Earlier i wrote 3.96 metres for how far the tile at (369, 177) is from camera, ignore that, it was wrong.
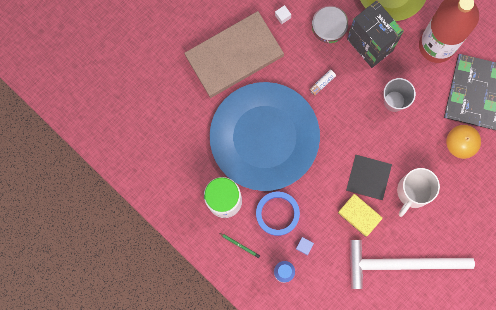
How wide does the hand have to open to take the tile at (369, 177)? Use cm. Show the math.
Depth ≈ 203.6 cm
Opposite edges: (350, 172), (387, 182)
Size in the image = √((387 - 350)² + (182 - 172)²) = 38 px
Focal length ≈ 870 px
Actual size = depth × size in the image / focal length = 203.6 × 38 / 870 = 8.9 cm
